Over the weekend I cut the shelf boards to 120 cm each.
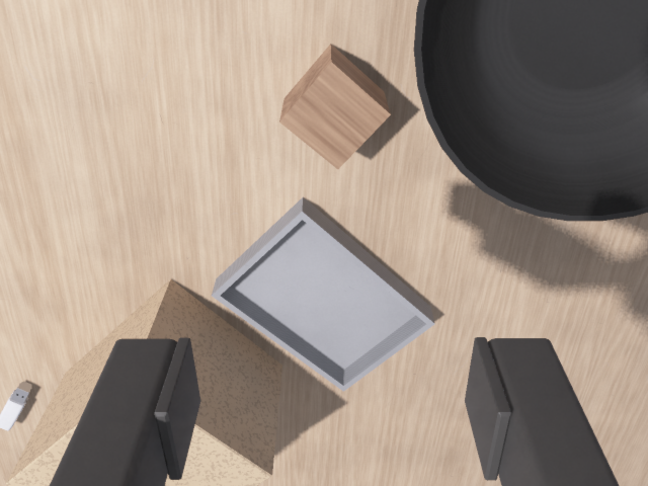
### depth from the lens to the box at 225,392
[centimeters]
32.1 cm.

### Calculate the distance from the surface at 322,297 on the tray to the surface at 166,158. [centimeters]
11.9 cm.

